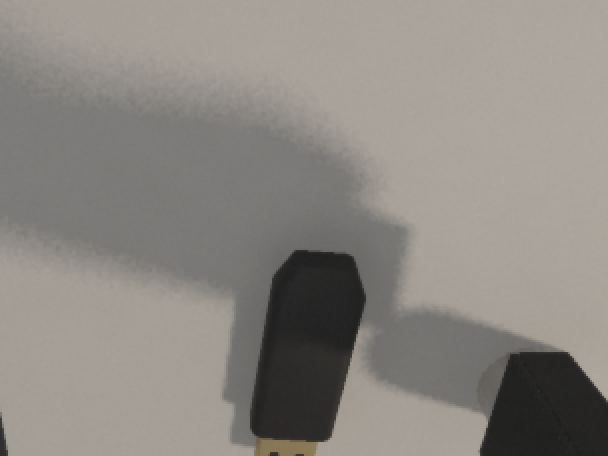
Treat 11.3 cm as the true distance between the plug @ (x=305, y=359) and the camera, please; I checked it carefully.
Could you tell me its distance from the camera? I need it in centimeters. 11.3
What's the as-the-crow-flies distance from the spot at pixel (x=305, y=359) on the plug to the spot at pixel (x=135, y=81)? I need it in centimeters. 5.2
